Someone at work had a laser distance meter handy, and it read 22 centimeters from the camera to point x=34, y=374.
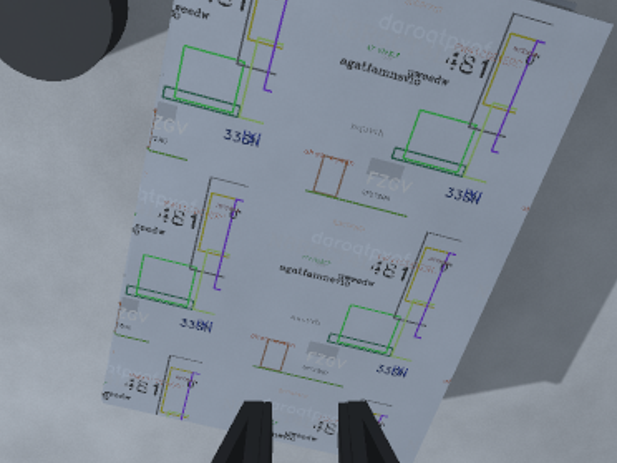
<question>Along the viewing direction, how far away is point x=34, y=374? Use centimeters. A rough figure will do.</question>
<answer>22 centimeters</answer>
